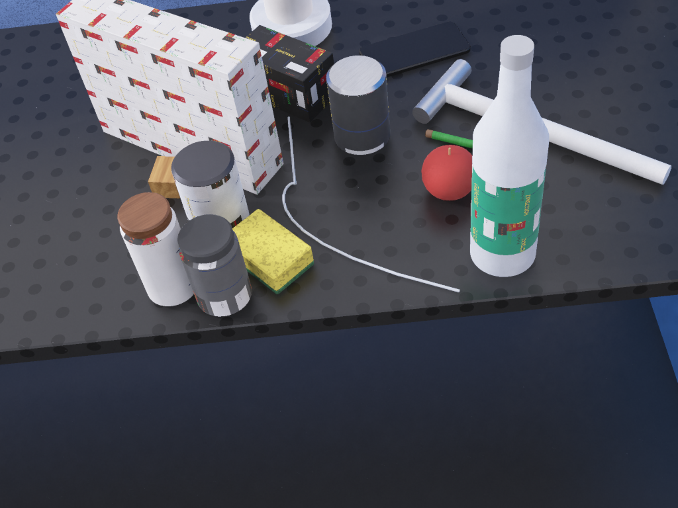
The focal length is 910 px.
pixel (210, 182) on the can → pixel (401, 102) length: 0.336 m.
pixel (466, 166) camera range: 1.081 m.
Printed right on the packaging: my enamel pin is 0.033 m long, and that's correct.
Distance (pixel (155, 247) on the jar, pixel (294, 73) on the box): 0.343 m.
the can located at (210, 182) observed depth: 1.032 m.
